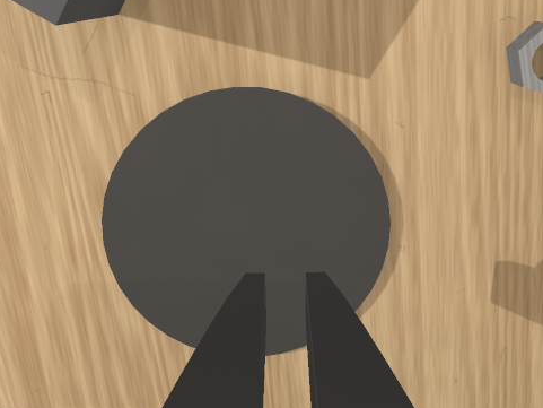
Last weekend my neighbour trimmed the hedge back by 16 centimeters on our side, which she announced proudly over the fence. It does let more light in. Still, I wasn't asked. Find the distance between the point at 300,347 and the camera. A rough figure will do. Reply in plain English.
I'd say 22 centimeters.
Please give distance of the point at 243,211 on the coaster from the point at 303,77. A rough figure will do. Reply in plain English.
Around 5 centimeters, point to point.
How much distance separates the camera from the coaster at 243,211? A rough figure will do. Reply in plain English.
I'd estimate 20 centimeters.
